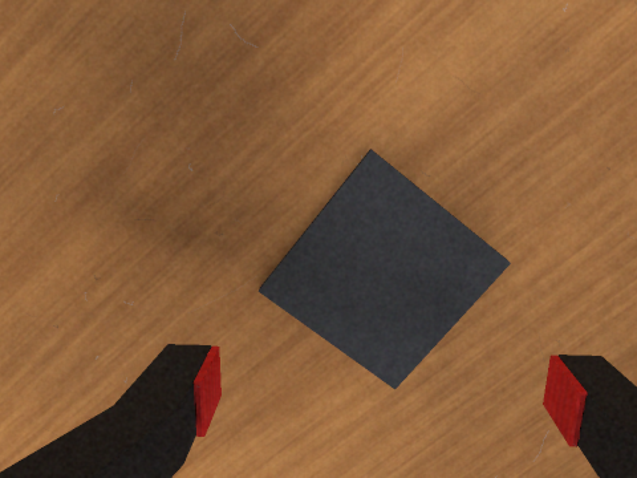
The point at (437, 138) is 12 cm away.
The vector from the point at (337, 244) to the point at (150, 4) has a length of 6.8 cm.
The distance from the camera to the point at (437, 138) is 12 cm.
